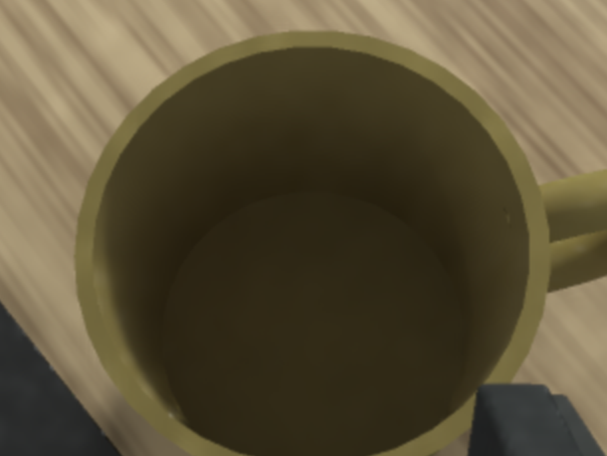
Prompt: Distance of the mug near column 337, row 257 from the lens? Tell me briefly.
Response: The mug near column 337, row 257 sits about 23.7 centimeters away.

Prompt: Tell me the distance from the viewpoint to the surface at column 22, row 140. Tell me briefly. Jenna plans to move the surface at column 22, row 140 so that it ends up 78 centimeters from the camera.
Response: That's 25.2 centimeters.

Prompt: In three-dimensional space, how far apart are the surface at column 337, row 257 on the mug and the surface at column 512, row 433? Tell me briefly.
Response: Around 14.4 centimeters.

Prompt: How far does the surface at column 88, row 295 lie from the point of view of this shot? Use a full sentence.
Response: The camera is 15.9 centimeters from the surface at column 88, row 295.

